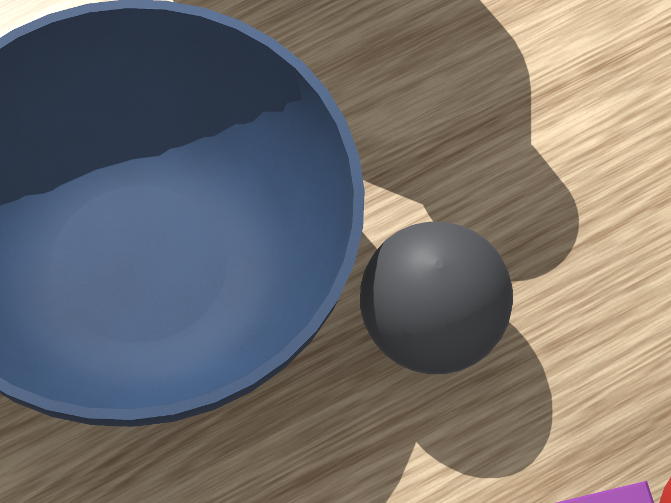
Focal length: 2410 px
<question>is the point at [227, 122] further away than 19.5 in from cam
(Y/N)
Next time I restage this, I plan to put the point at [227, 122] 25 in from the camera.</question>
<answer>Y</answer>
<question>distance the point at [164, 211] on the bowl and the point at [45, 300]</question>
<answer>about 1.7 in</answer>
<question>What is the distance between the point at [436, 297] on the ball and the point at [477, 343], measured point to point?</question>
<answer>about 0.7 in</answer>
